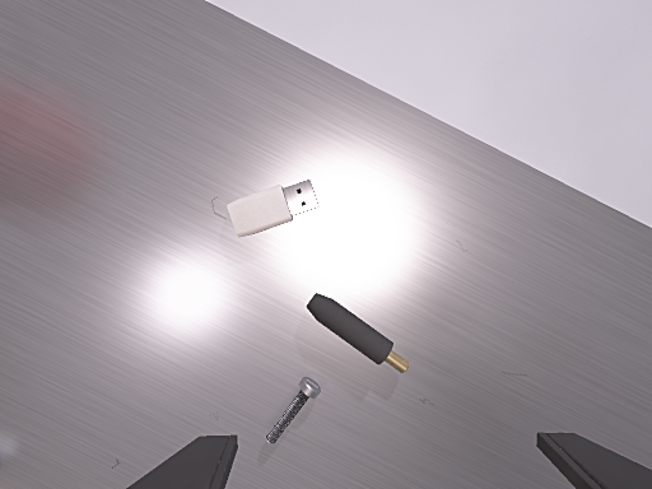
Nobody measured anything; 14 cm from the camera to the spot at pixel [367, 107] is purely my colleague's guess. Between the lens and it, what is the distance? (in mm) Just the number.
164
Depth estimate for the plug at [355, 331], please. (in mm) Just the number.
161
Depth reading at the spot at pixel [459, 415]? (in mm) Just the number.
174
